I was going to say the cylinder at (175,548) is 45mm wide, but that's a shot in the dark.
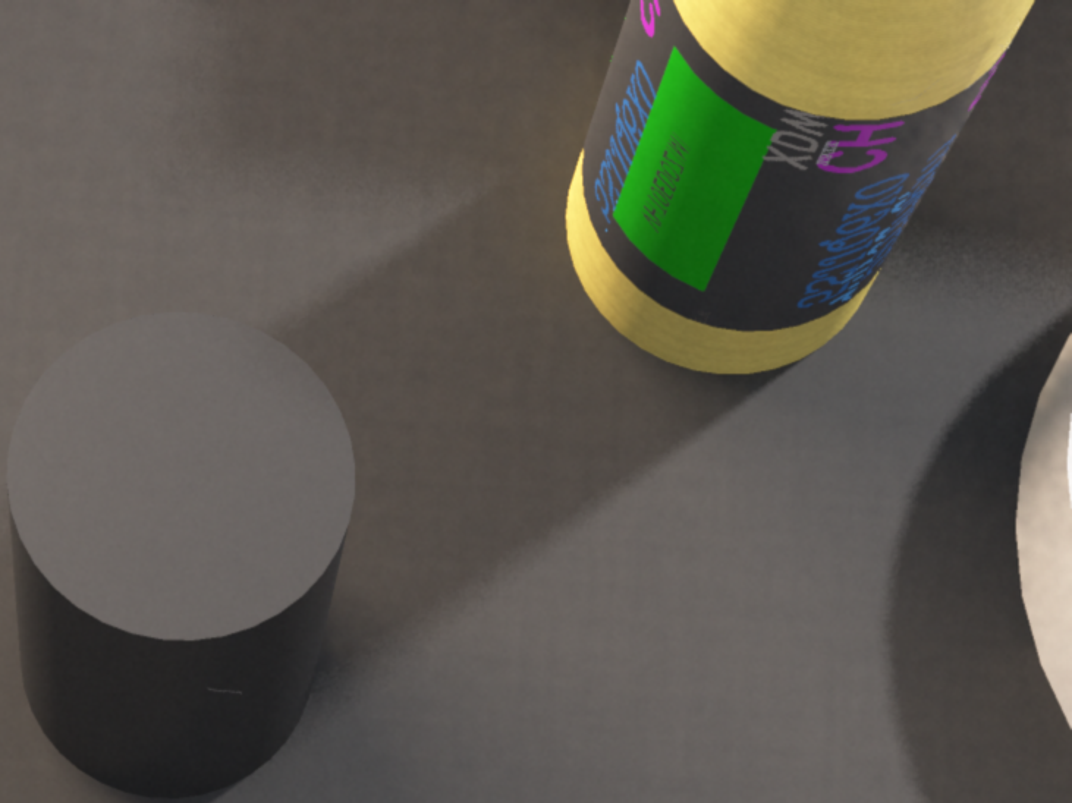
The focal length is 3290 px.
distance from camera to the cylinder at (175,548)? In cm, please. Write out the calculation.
Actual size ≈ 3.6 cm
Opposite edges: (12, 555), (340, 555)
Size in pixels = 340 − 12 = 328 px
Distance from the camera = focal length × actual size ÷ size in pixels = 3290 × 3.6 ÷ 328 = 36.1 cm
